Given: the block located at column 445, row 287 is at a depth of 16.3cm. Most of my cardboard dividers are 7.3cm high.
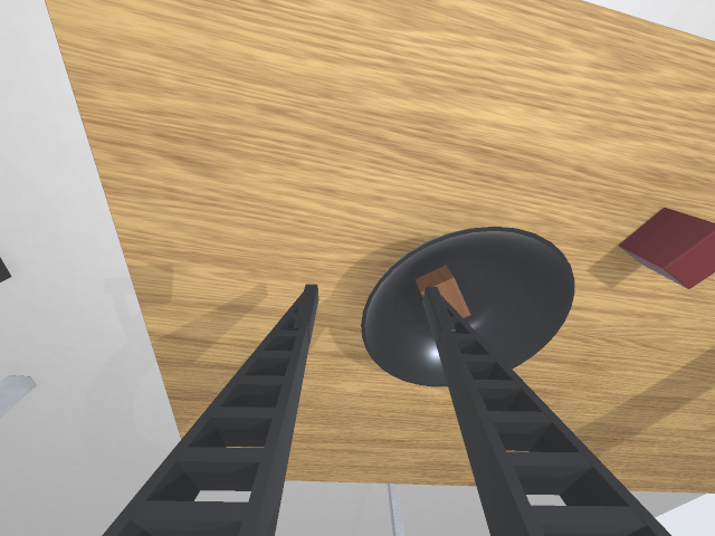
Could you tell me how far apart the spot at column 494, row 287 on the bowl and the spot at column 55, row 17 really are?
26.2cm
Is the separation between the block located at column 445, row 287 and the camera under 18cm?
yep
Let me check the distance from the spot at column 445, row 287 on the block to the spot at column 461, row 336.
7.5cm
